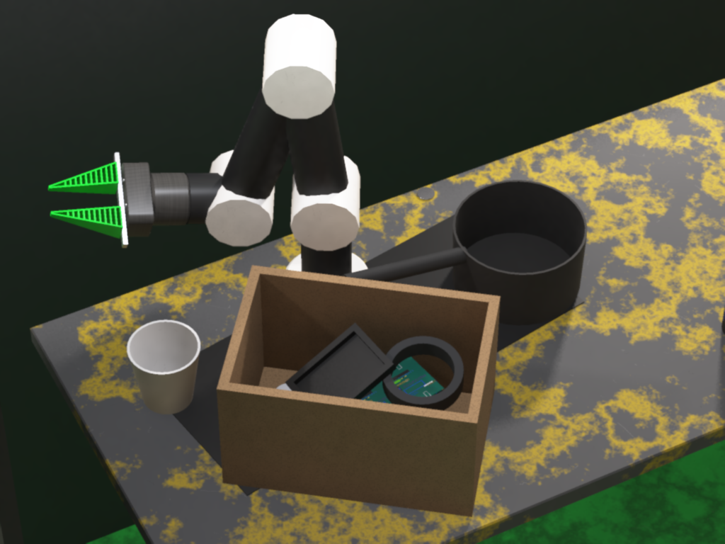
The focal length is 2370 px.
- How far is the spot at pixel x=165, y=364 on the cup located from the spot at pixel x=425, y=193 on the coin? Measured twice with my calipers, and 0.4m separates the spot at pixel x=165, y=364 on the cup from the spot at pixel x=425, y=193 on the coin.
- The straight-line distance between the spot at pixel x=165, y=364 on the cup and the spot at pixel x=425, y=193 on the coin is 0.4m.
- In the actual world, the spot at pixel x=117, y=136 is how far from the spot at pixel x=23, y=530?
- As the crow flies, the spot at pixel x=117, y=136 to the spot at pixel x=23, y=530 is 0.67m.
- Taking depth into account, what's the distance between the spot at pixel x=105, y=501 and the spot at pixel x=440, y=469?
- The spot at pixel x=105, y=501 and the spot at pixel x=440, y=469 are 0.99m apart.
